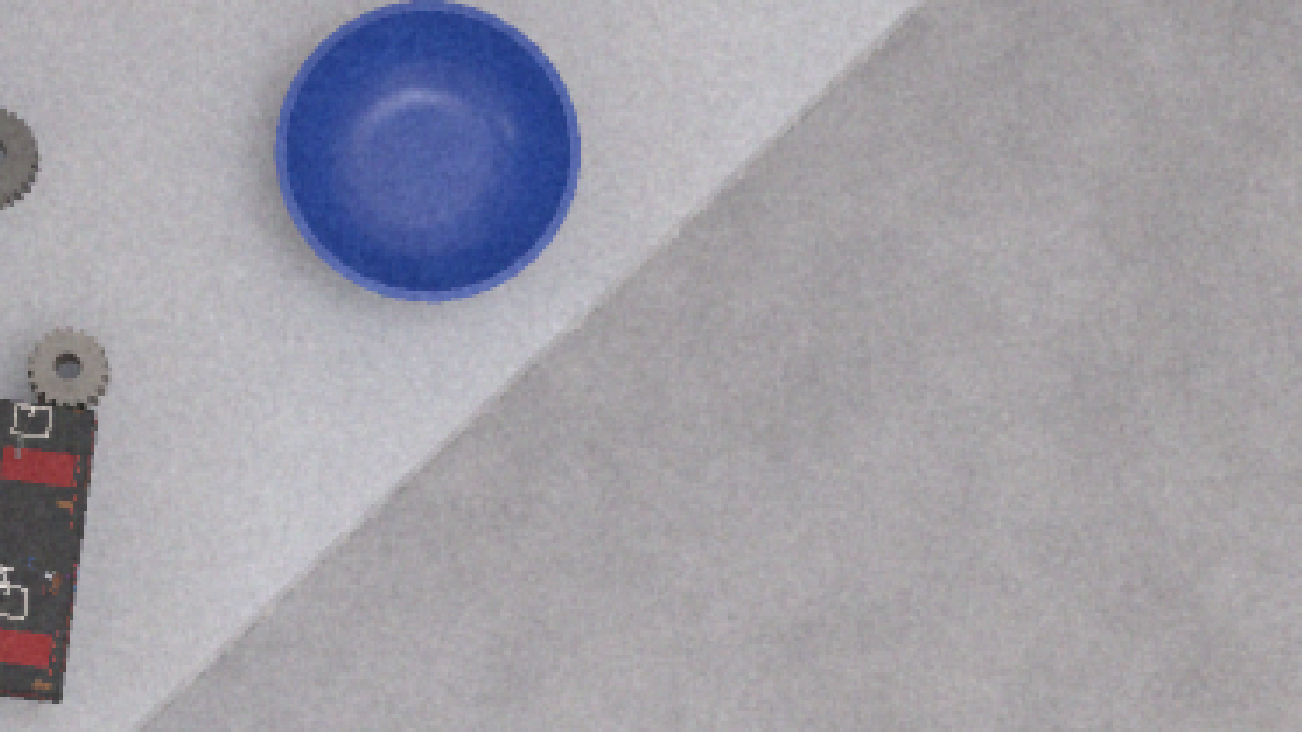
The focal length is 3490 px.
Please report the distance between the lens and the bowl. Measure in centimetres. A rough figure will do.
Roughly 100 centimetres from the viewpoint.
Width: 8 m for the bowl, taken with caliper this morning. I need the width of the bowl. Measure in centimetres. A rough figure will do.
Roughly 8 centimetres. The 8 m figure must have the wrong number or unit.
